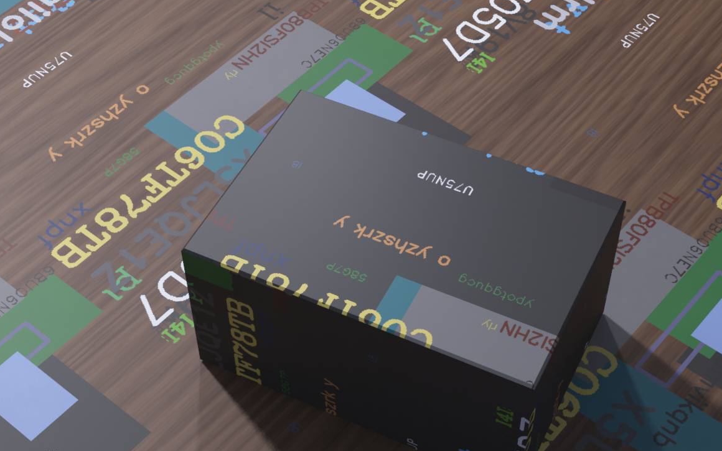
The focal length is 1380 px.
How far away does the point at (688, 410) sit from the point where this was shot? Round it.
18 inches
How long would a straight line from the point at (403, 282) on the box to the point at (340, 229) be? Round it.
1 inch
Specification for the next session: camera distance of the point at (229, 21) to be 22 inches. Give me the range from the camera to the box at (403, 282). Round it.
16 inches
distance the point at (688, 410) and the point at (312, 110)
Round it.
6 inches
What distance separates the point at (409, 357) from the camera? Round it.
16 inches
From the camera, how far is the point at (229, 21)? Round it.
23 inches
